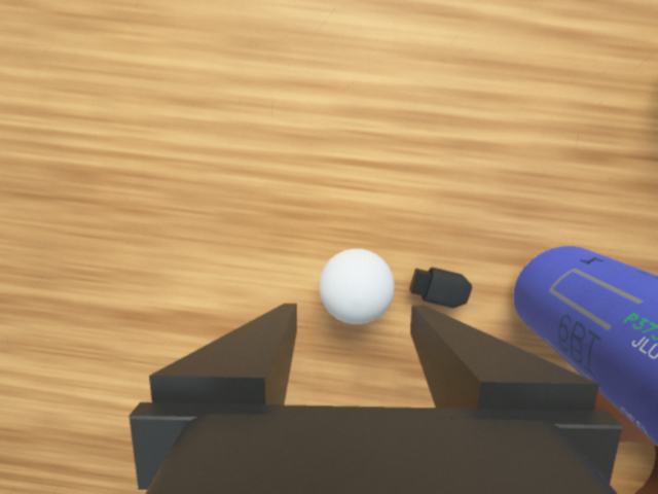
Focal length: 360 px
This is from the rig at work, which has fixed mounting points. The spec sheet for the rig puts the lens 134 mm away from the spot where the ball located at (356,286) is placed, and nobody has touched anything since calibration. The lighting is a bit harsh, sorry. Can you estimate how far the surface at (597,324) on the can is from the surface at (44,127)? 222 mm
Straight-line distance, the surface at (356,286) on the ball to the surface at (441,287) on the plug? 43 mm
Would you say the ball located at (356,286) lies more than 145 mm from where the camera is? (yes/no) No.
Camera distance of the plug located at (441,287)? The depth is 154 mm.
